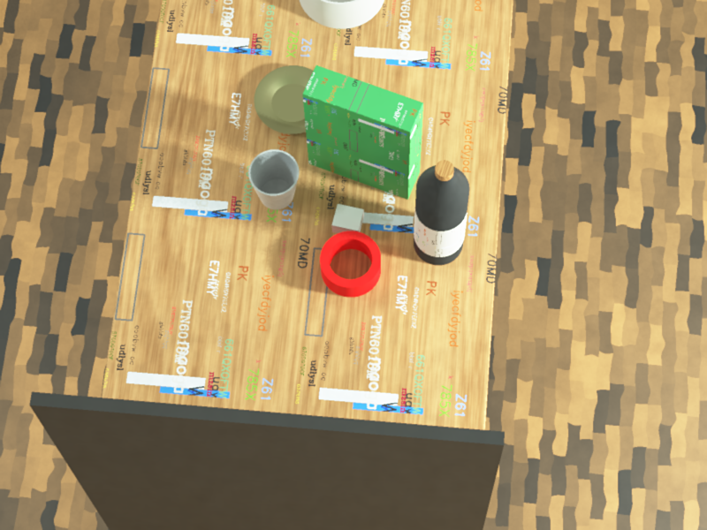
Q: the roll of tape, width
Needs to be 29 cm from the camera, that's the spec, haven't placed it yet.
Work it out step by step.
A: Distance ≈ 299.1 cm
Endpoints: (320, 264), (380, 264)
Size in pixels = 380 - 320 = 60 px
Focal length ≈ 1730 px
Actual size = distance * size in pixels / focal length = 299.1 * 60 / 1730 = 10.4 cm
